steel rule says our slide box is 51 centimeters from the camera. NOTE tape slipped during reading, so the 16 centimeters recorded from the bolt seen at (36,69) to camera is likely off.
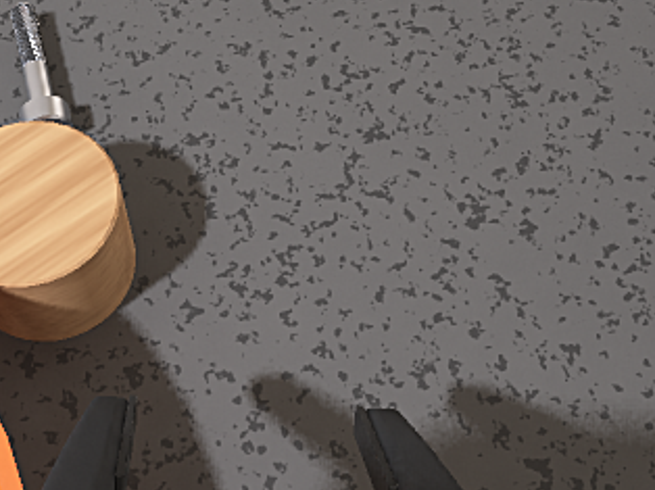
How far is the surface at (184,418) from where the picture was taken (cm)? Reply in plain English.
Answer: Close to 19.8 centimeters.
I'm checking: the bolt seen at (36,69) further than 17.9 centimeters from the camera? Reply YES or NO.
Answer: YES
